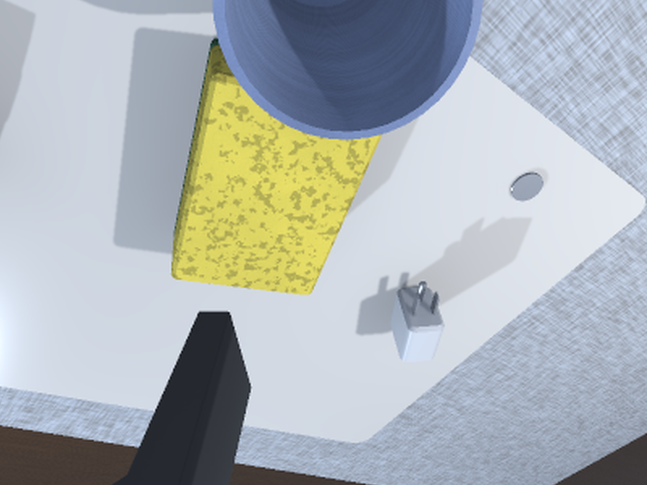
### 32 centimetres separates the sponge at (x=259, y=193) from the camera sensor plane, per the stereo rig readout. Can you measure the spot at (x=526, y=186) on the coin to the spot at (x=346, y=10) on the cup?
approximately 19 centimetres

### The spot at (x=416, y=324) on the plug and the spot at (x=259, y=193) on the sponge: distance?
approximately 17.6 centimetres

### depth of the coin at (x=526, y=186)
approximately 39.5 centimetres

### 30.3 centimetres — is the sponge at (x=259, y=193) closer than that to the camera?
no

